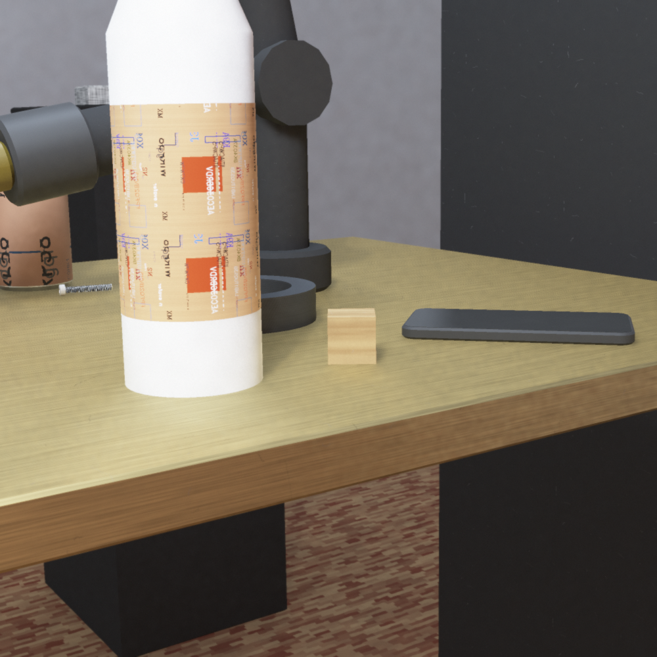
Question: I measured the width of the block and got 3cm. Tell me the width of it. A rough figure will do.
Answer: 3cm

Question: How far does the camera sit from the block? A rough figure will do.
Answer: 68cm

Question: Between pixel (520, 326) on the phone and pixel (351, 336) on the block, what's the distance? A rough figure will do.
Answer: 14cm

